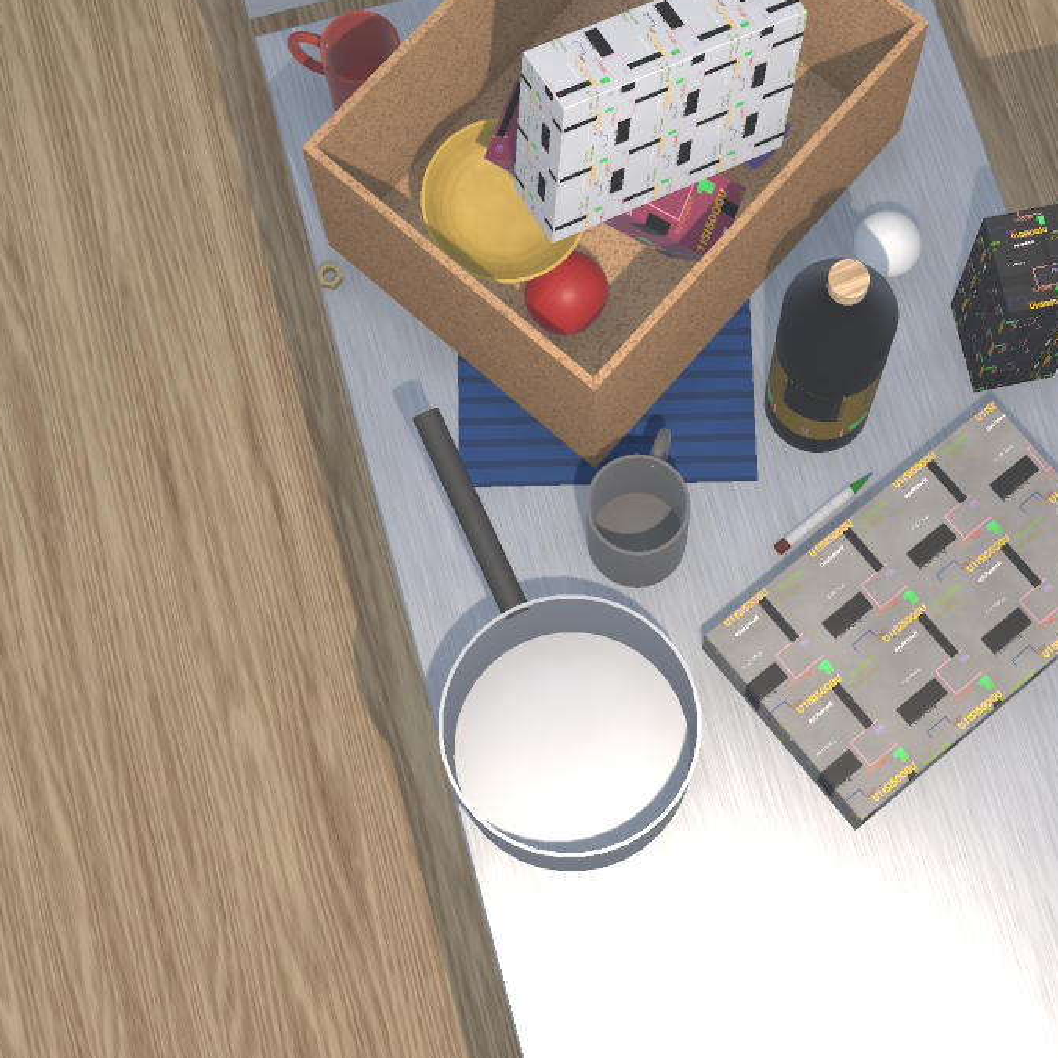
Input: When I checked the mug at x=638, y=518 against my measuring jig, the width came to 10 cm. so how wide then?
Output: From what you told me, 10 cm.
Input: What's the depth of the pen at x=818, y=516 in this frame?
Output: 264 cm.
